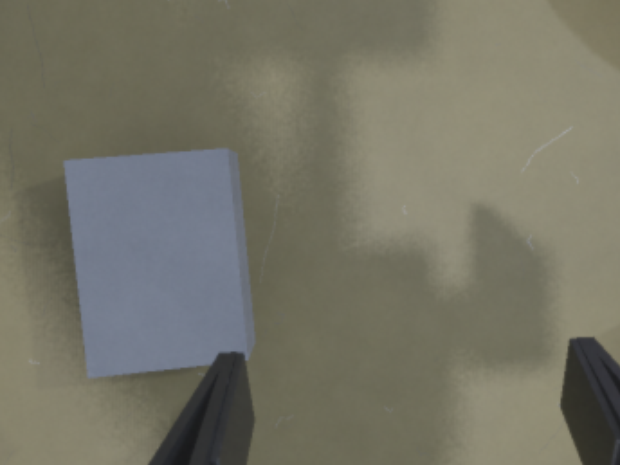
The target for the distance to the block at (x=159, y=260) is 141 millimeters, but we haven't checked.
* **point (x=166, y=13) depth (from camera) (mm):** 208
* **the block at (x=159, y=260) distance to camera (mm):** 188
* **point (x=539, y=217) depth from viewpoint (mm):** 211
